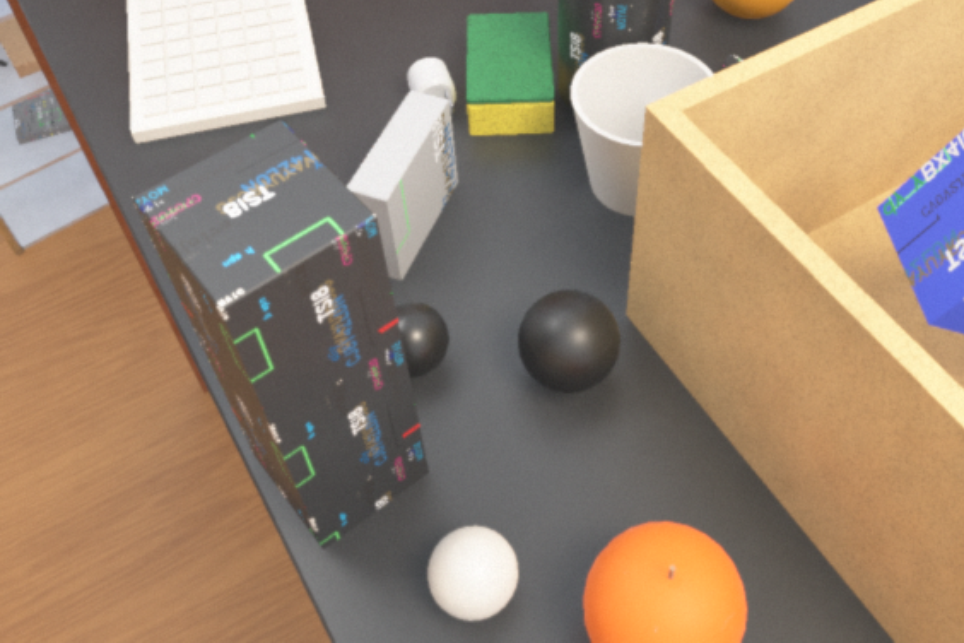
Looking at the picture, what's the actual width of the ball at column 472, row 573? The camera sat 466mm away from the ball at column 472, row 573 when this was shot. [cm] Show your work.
Depth = 46.6 cm, as given
Opposite edges: (429, 573), (517, 573)
Size in pixels = 517 - 429 = 88 px
Focal length ≈ 1040 px
True size = depth * size in pixels / focal length = 46.6 * 88 / 1040 = 3.9 cm
